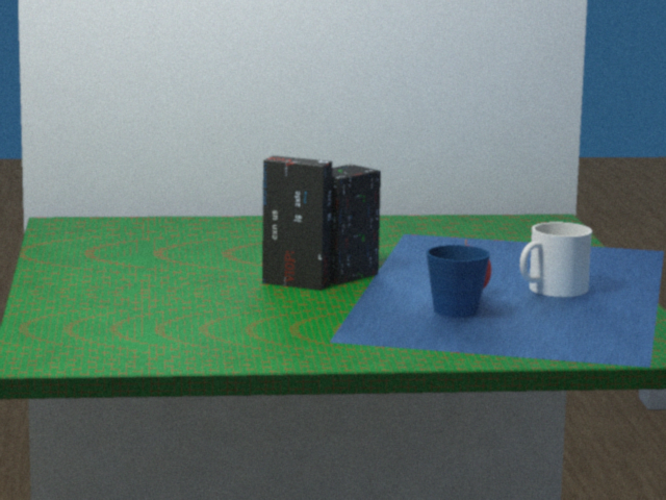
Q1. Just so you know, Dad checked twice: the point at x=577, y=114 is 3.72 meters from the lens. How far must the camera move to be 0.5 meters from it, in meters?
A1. 3.22 meters

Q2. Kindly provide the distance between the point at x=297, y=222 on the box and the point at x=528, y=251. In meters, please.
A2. 0.39 meters

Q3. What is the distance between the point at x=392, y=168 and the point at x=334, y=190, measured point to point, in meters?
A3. 0.57 meters

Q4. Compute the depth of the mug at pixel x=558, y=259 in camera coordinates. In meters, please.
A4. 3.13 meters

